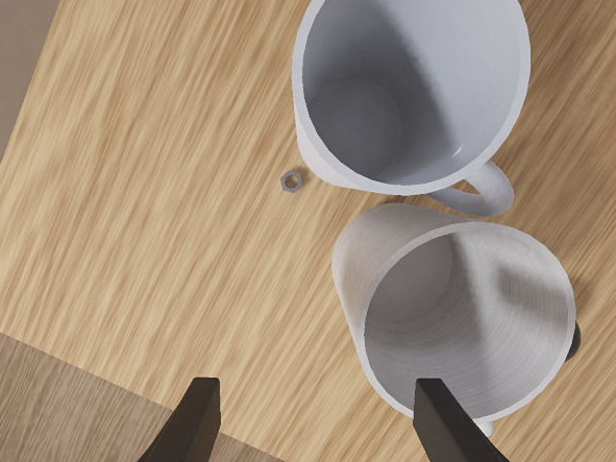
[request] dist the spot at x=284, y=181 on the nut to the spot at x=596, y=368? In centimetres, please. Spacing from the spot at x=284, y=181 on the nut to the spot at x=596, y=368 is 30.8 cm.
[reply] 30.8 cm
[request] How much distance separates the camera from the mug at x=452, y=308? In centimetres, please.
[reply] 22.6 cm
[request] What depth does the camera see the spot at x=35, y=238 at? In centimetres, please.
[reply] 23.9 cm
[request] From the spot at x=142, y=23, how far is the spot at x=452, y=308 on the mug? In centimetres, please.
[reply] 29.6 cm
